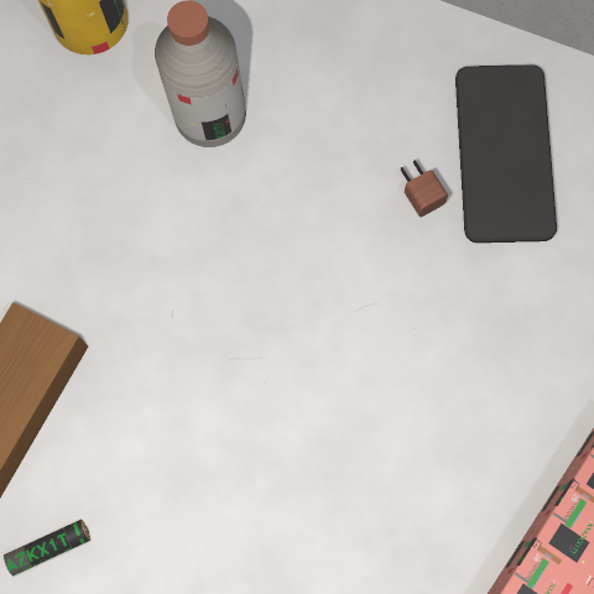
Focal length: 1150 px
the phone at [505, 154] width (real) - 77 millimeters
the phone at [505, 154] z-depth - 992 millimeters
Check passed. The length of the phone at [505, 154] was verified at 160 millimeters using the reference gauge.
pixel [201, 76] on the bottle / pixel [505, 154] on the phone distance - 276 millimeters
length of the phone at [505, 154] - 160 millimeters
